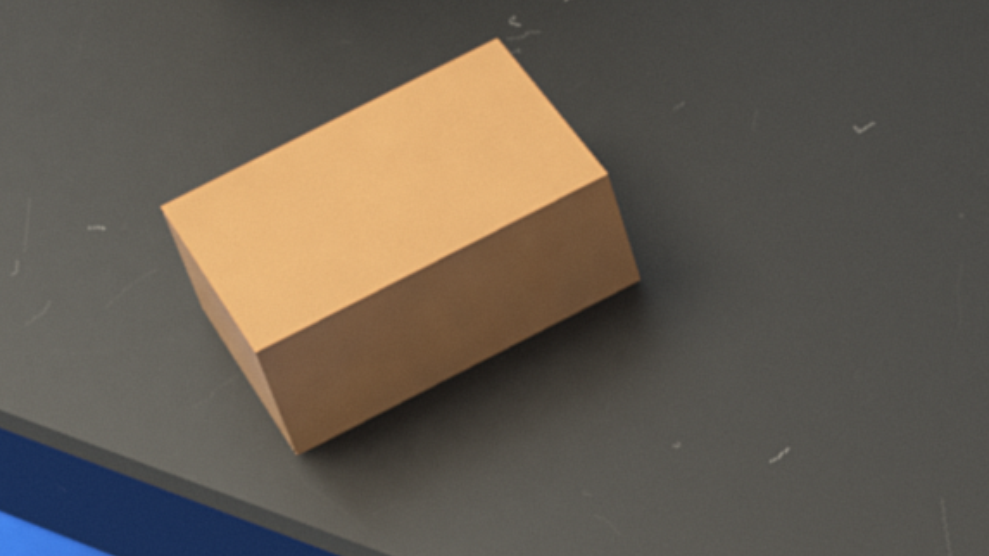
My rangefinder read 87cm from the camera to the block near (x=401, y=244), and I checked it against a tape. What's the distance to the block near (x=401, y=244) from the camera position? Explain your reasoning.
Distance from the camera = 87.0 cm (given)
There's nothing to calculate: the depth is 87.0 cm.
